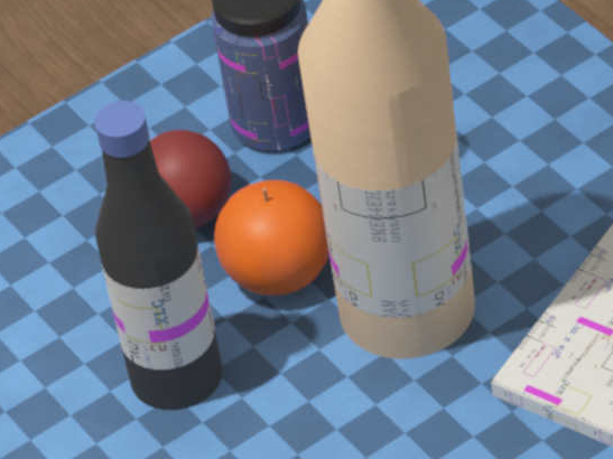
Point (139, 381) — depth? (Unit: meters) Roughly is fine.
Seen from the camera, point (139, 381) lies at a depth of 1.9 m.

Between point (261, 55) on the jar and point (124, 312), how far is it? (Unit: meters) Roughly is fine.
The direct distance between point (261, 55) on the jar and point (124, 312) works out to 0.2 m.

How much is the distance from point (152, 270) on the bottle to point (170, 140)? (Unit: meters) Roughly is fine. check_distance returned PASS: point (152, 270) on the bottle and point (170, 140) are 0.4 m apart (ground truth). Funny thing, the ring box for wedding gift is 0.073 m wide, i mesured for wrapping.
Point (152, 270) on the bottle and point (170, 140) are 0.4 m apart.

